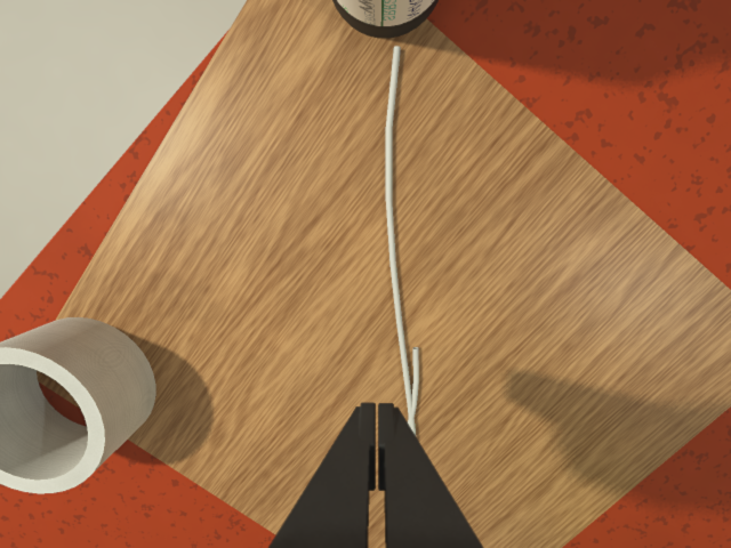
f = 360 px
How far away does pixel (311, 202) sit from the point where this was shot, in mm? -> Around 217 mm.
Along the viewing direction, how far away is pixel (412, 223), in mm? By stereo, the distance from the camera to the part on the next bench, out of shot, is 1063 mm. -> Around 218 mm.
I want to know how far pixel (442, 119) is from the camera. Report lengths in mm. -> Around 204 mm.
